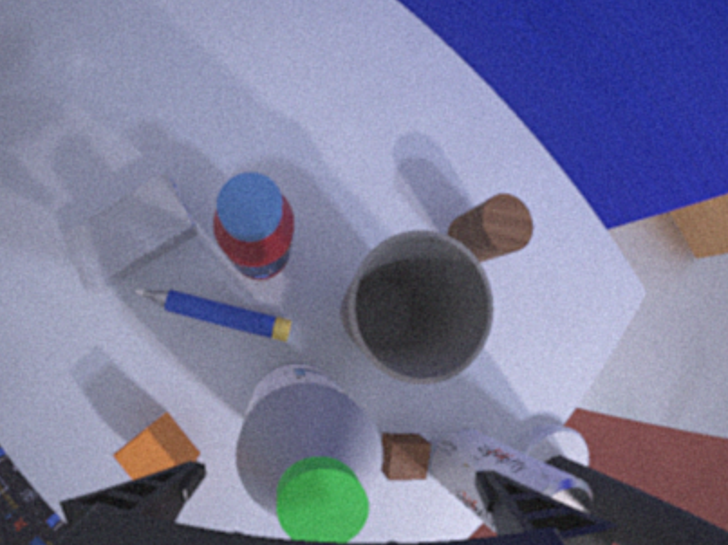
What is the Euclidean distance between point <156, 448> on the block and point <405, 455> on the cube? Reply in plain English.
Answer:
The 3D distance between point <156, 448> on the block and point <405, 455> on the cube comes to 16.6cm.
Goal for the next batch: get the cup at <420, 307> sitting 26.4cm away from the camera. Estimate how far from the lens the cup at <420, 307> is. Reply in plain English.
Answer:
Seen from the camera, the cup at <420, 307> lies at a depth of 28.1cm.
